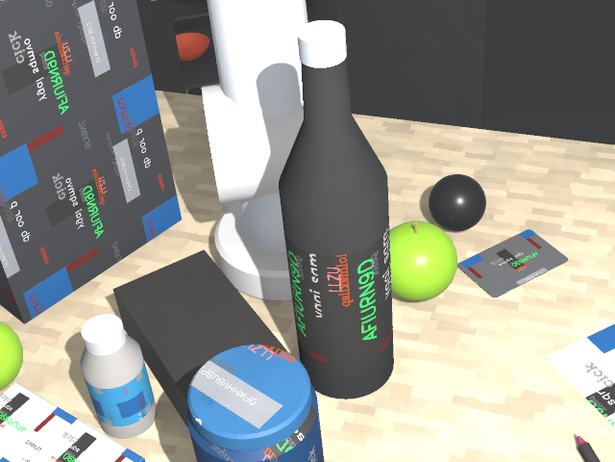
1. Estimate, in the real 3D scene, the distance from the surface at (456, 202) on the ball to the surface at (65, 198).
0.345 meters
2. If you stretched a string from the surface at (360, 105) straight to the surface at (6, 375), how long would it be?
1.499 meters
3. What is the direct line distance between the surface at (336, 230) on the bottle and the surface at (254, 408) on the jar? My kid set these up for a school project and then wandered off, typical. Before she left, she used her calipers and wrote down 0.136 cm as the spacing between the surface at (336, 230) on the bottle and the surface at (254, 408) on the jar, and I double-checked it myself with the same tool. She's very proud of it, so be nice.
It looks closer to 0.136 meters, so I'd double-check that 0.136 cm.
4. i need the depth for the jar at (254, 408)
0.587 meters
